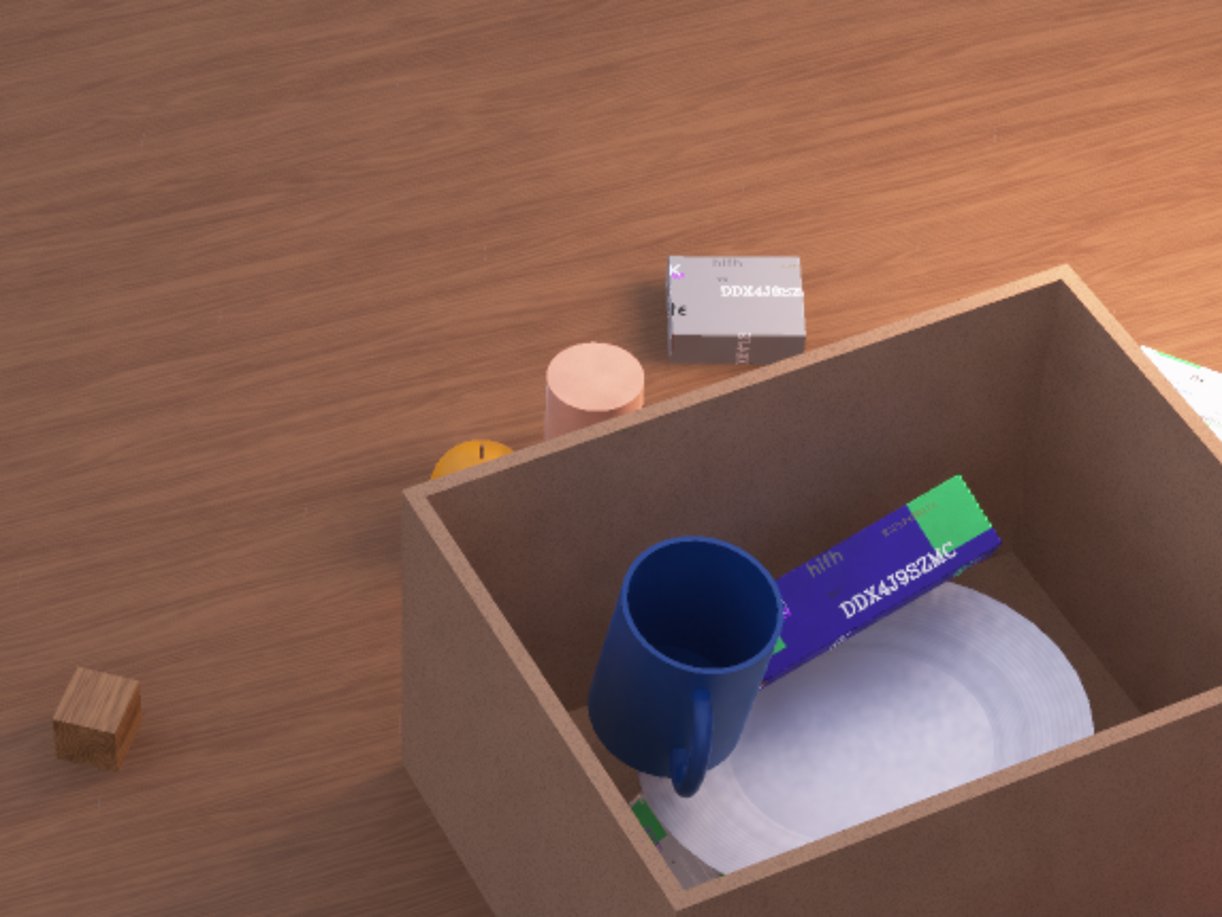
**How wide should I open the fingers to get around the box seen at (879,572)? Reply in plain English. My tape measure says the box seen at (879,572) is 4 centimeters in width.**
4 centimeters

